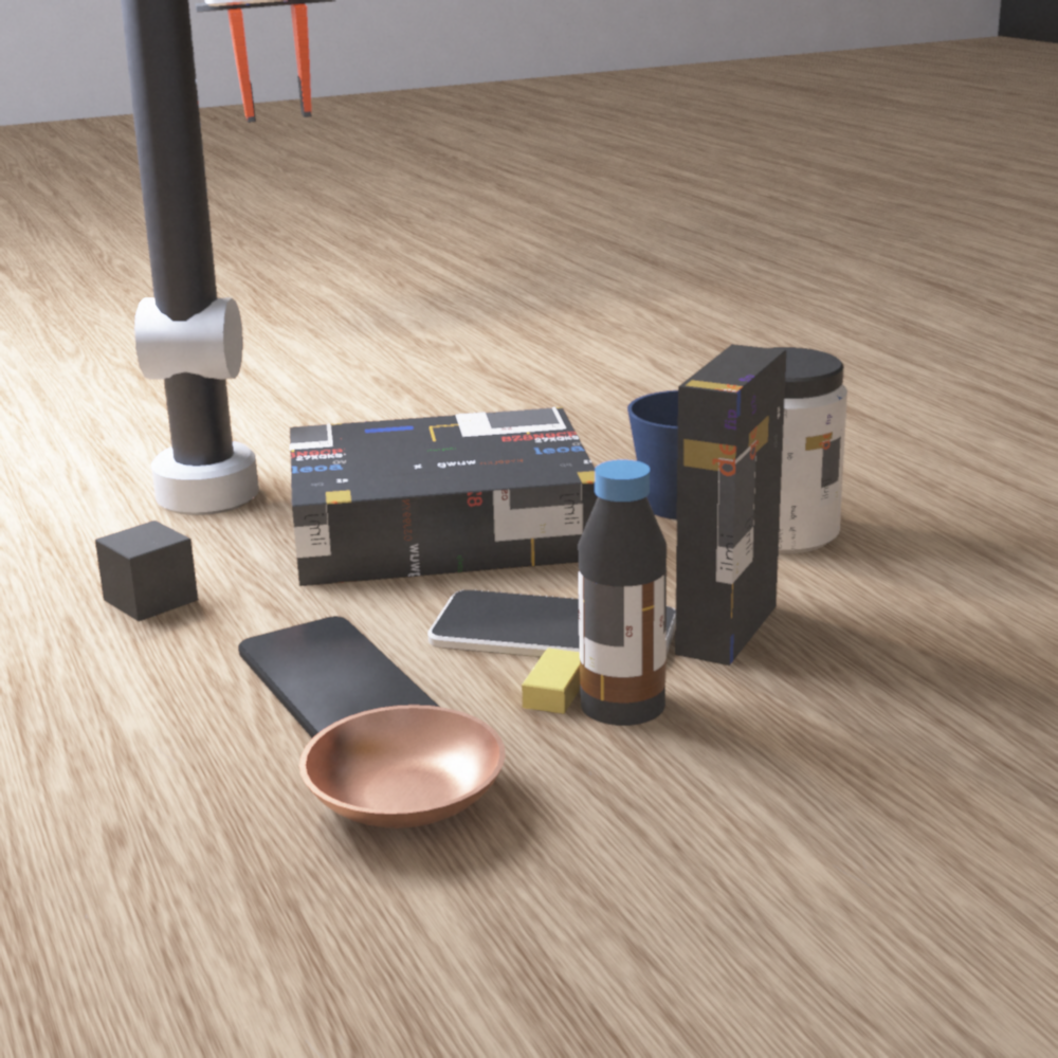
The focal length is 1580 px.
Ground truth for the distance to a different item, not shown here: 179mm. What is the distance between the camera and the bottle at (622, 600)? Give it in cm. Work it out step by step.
Physical size ≈ 4.8 cm
Edge pixels: (579, 593), (666, 593)
Size in pixels = 666 − 579 = 87 px
Depth = focal length × physical size / size in pixels = 1580 × 4.8 / 87 = 87.2 cm
